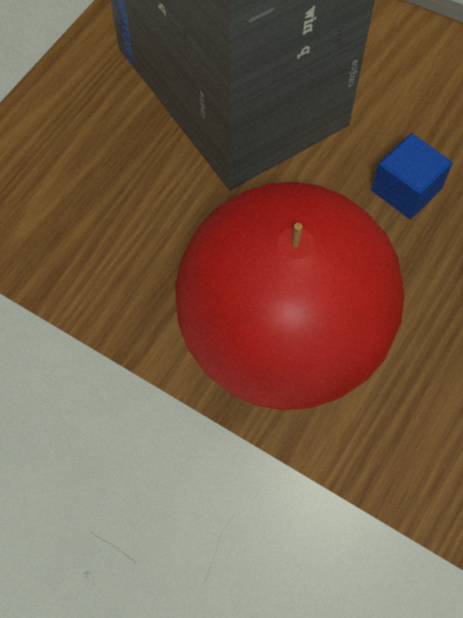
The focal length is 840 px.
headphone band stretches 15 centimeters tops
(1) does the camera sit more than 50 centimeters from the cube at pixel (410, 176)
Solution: no
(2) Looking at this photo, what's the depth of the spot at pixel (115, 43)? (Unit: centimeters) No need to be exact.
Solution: 40 centimeters or so.
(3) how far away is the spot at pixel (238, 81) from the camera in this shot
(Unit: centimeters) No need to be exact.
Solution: Its depth is about 30 centimeters.
